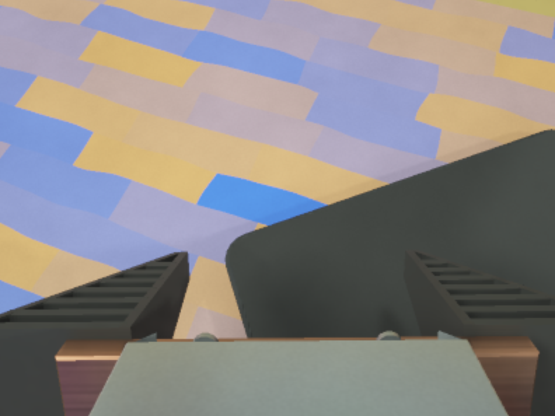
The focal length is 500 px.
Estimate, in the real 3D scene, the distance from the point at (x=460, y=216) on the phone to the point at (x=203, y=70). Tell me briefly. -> Somewhere around 13.7 cm.
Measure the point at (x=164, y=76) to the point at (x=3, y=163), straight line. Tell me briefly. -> Somewhere around 8 cm.
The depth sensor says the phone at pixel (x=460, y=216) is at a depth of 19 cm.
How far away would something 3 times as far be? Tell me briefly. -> Going by the figure you gave, it's 57 cm.
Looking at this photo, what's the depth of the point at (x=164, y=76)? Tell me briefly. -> 24.1 cm.
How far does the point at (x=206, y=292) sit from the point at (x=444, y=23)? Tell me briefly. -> Straight line: 17.7 cm.
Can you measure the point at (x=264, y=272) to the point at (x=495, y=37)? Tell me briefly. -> Straight line: 16.6 cm.
